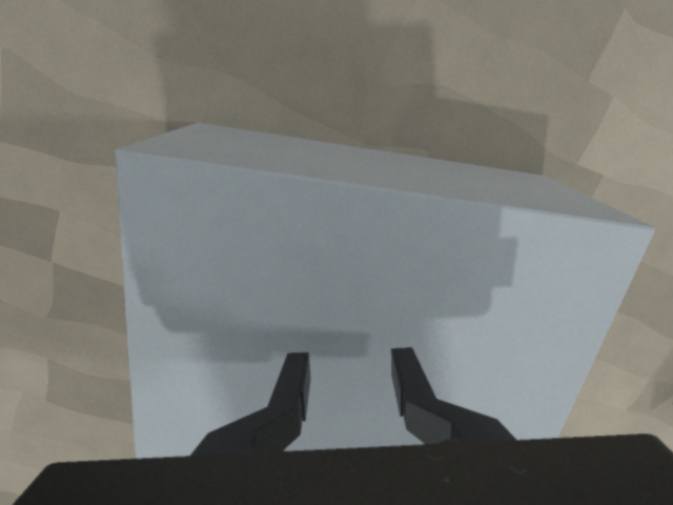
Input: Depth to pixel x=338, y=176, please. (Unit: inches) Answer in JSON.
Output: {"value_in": 5}
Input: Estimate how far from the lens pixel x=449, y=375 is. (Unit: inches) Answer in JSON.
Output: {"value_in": 5.8}
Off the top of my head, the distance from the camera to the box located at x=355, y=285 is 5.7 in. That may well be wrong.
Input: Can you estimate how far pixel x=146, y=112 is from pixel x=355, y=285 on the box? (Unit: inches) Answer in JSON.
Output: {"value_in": 5}
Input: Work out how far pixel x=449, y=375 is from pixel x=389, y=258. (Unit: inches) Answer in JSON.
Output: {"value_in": 2.1}
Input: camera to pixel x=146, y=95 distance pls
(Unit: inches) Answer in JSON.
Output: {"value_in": 7.1}
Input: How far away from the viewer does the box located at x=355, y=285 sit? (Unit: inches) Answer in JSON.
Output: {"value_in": 5.2}
